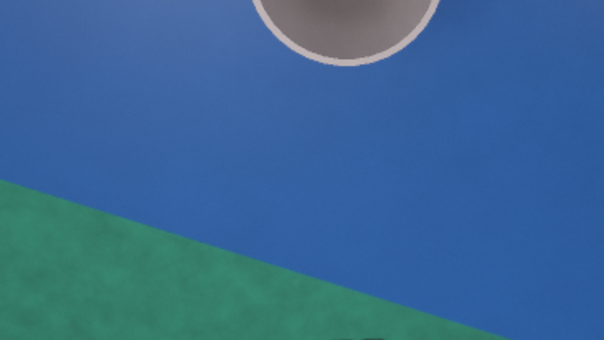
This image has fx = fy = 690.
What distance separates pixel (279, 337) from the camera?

That's 1610 millimetres.

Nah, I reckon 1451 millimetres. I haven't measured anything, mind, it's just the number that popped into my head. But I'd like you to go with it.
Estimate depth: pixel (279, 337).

Its depth is about 1610 millimetres.

